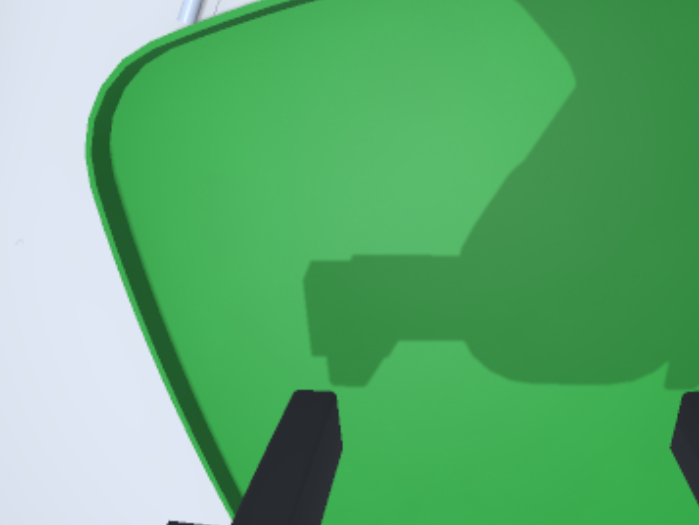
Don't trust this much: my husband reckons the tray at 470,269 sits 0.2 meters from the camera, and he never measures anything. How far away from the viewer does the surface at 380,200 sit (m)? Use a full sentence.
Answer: Along the camera's viewing axis, the surface at 380,200 is 0.149 meters out.
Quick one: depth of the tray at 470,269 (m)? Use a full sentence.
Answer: The camera is separated from the tray at 470,269 by 0.15 meters.
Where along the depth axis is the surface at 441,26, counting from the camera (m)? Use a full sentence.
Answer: Seen from the camera, the surface at 441,26 lies at a depth of 0.131 meters.
